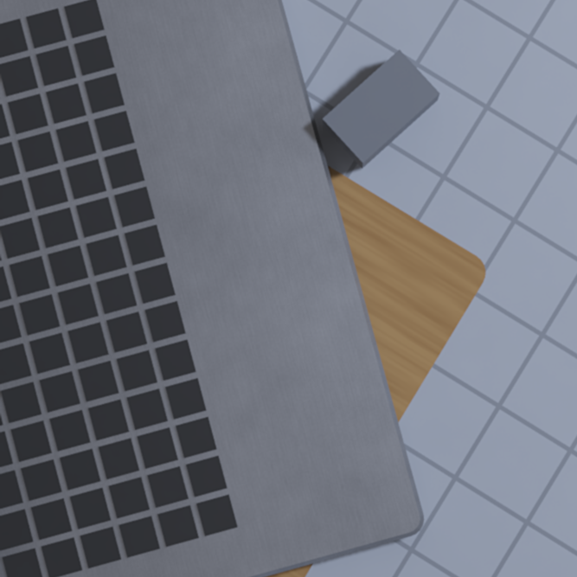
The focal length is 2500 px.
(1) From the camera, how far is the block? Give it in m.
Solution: 1.19 m
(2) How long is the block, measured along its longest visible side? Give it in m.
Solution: 0.051 m
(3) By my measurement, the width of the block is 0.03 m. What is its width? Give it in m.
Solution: 0.03 m
